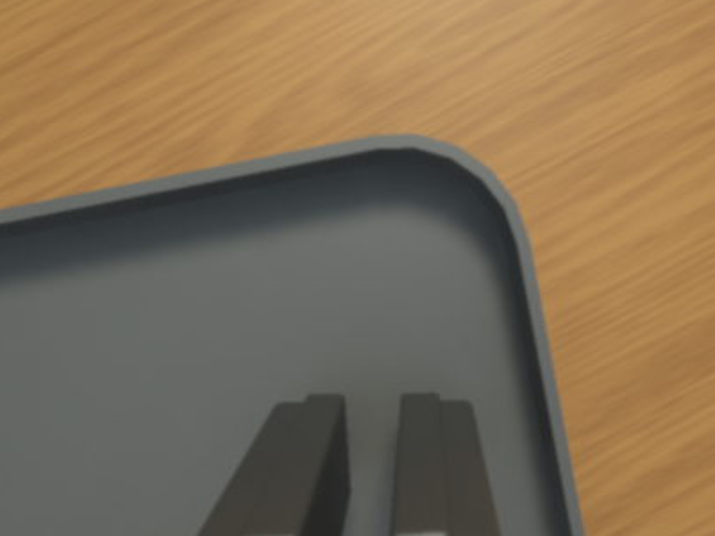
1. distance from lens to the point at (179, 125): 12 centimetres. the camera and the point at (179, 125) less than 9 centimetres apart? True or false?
False.
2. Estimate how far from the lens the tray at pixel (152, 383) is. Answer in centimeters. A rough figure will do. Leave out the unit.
12
